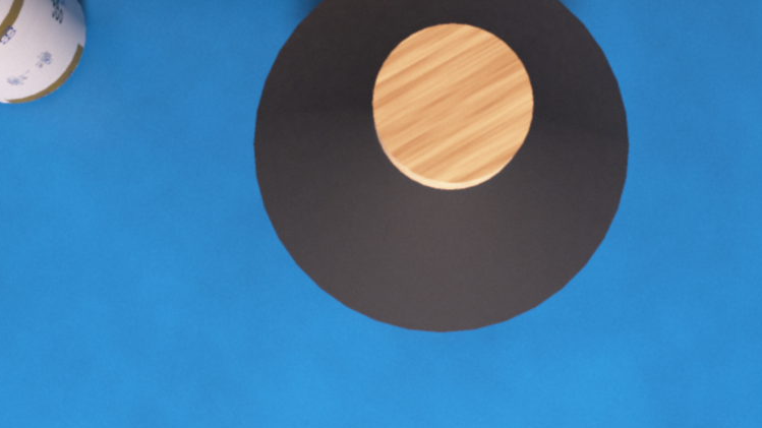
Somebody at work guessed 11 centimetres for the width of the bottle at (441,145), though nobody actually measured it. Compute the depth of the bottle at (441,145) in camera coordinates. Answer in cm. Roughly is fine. 31 centimetres
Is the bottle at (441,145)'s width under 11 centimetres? Yes
